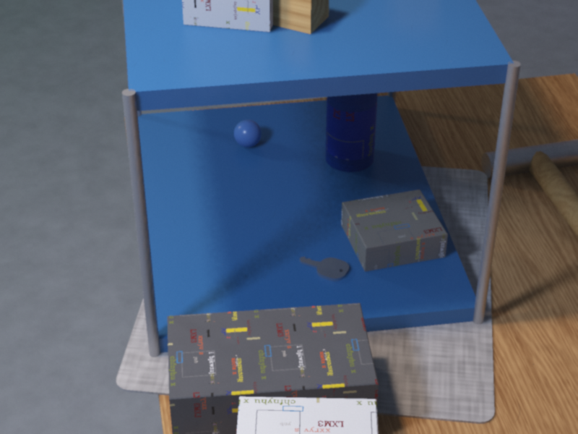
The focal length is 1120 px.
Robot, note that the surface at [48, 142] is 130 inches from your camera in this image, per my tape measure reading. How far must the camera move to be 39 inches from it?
It works out to 91 inches.

